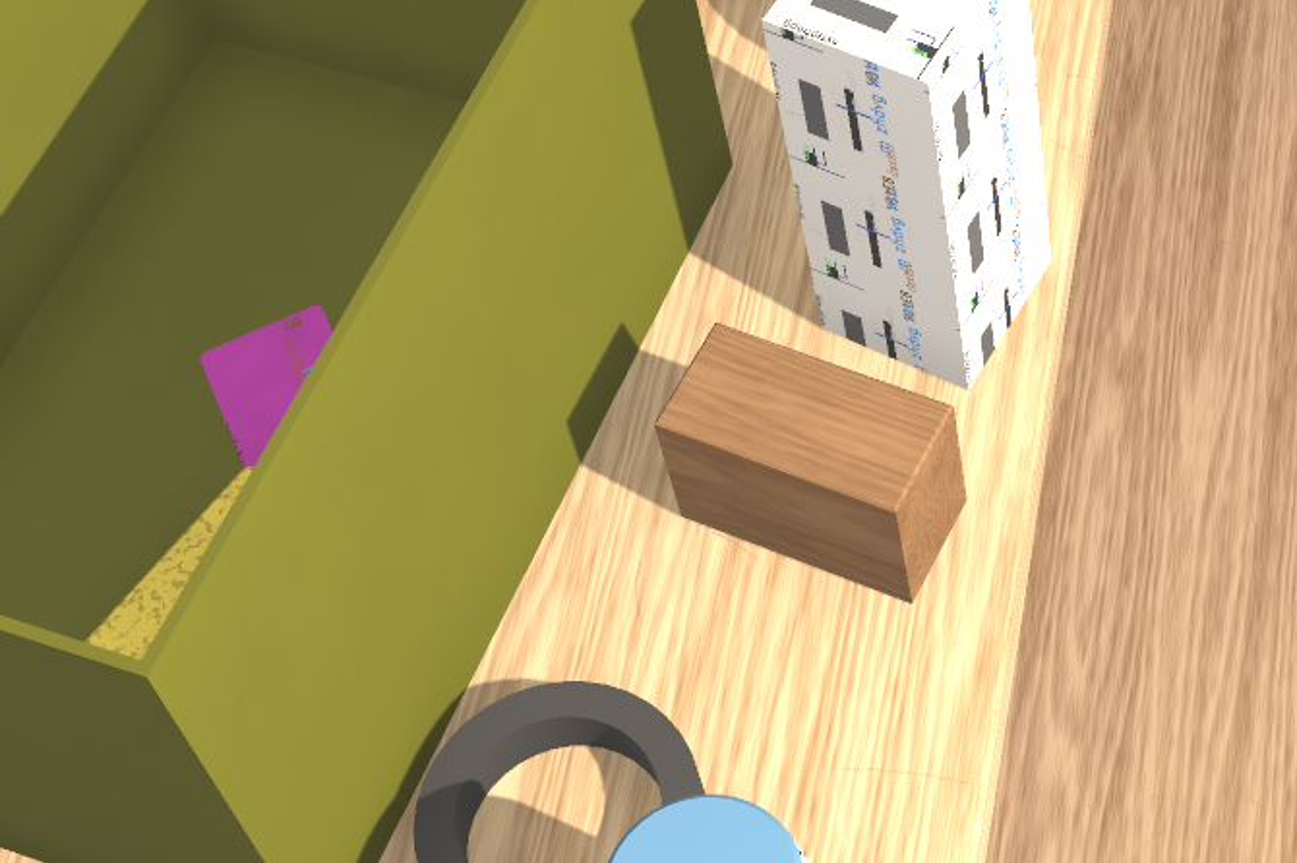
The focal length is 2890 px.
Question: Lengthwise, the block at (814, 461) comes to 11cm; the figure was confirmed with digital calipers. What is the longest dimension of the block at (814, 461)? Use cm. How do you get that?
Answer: Physical span = 11.0 cm (as stated)
Answer: 11.0 cm
